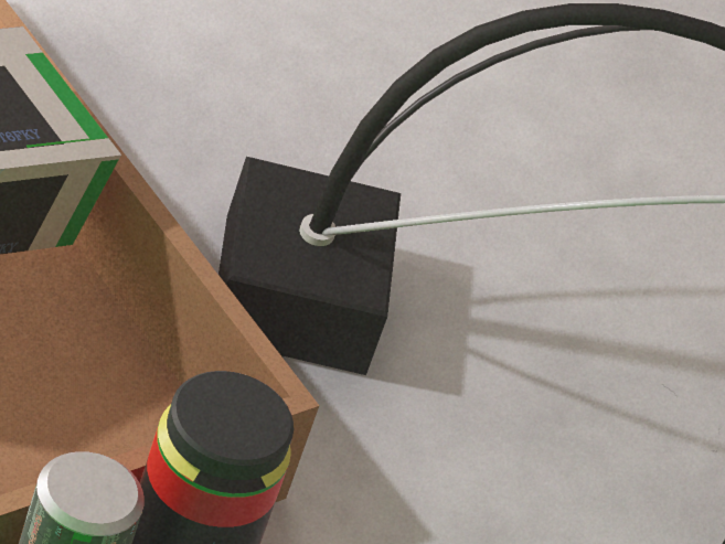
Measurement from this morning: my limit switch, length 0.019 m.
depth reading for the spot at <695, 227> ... 2.66 m
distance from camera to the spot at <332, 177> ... 2.47 m
